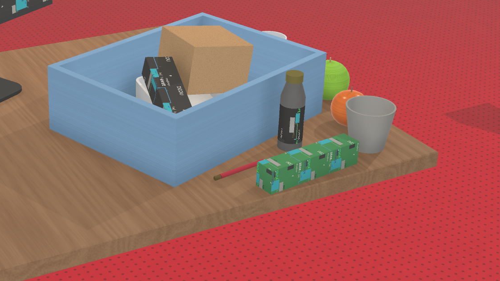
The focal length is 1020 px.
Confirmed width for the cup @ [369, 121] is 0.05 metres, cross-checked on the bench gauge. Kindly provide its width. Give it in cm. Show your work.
Actual size = 5.0 cm (given)
No estimate is needed, so the answer is 5.0 cm.
